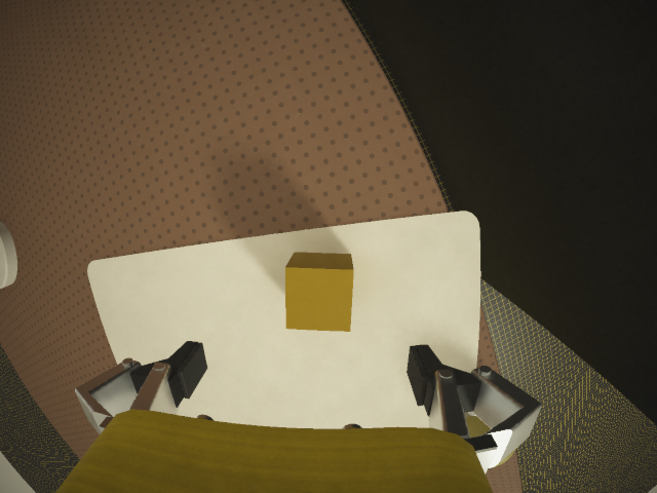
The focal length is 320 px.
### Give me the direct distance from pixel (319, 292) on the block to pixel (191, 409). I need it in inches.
8.8 inches

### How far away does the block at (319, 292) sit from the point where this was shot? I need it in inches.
8.6 inches

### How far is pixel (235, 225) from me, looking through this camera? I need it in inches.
10.2 inches

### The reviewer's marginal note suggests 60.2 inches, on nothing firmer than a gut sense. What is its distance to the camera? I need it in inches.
10.2 inches

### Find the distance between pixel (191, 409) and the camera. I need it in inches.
11.9 inches

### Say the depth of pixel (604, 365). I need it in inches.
17.1 inches

